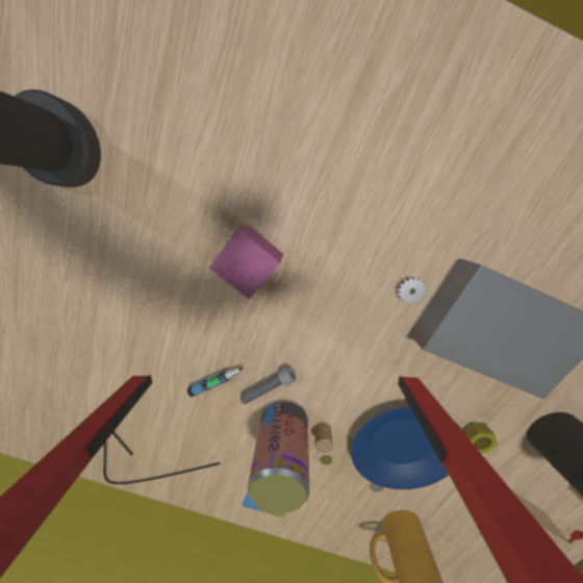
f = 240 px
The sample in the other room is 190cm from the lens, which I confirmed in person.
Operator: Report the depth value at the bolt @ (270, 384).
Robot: 34cm
